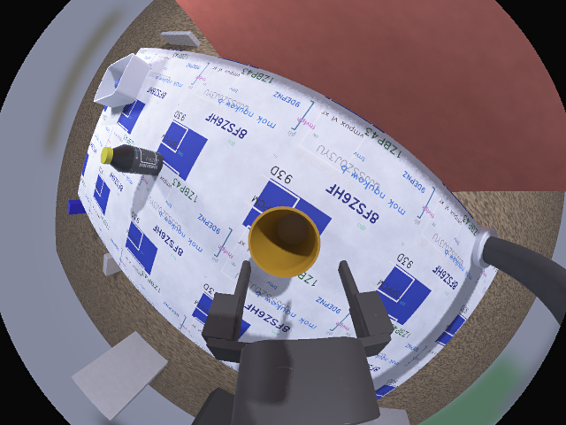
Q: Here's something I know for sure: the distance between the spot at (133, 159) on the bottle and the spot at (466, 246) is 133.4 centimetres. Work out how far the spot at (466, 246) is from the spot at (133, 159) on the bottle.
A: 133.4 centimetres
